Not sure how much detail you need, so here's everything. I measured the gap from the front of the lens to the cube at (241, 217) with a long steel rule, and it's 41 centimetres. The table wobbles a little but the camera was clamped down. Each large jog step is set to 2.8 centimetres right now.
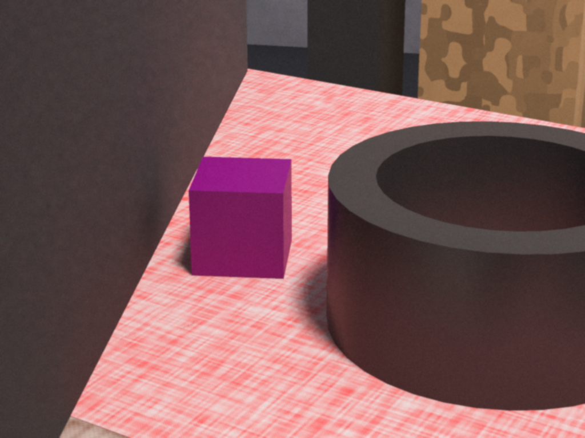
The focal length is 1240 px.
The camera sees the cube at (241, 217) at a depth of 41 centimetres.
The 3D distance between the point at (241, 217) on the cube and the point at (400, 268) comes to 9 centimetres.
